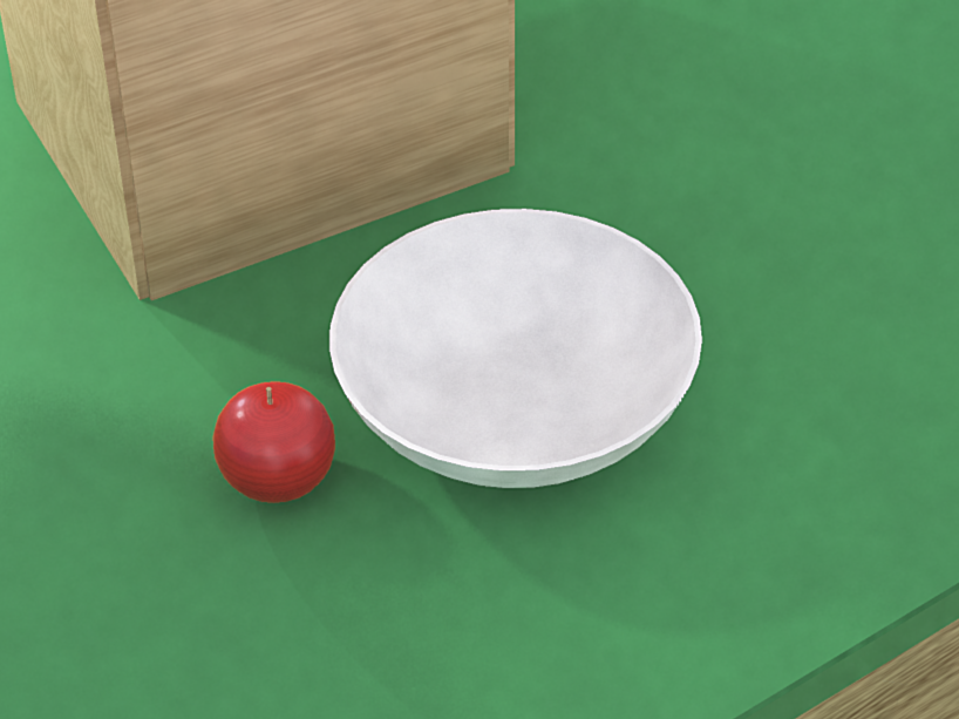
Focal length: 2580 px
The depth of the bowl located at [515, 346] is 1.4 m.
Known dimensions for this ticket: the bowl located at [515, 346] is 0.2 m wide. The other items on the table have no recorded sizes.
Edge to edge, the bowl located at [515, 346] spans 0.2 m.
